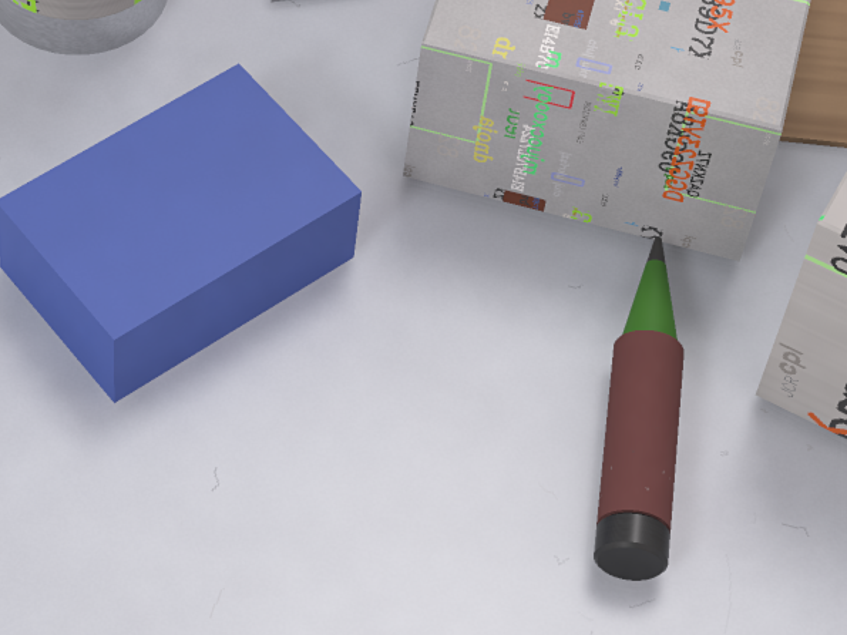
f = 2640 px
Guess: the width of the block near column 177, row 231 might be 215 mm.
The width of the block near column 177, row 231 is 82 mm.
